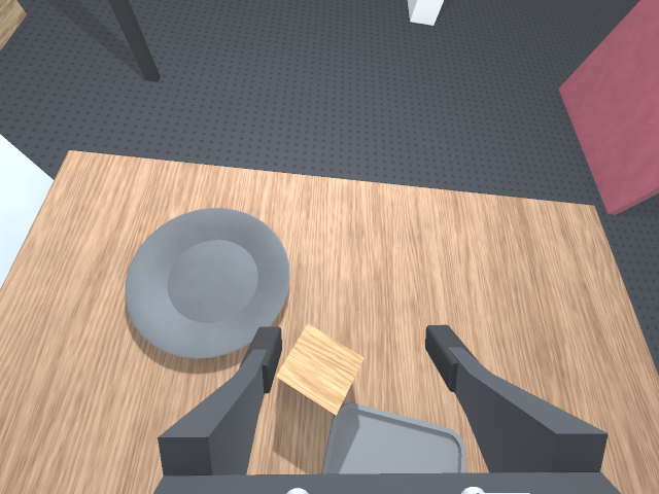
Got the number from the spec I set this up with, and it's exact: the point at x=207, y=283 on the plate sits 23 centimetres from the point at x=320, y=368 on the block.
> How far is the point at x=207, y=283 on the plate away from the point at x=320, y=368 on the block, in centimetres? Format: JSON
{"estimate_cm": 23}
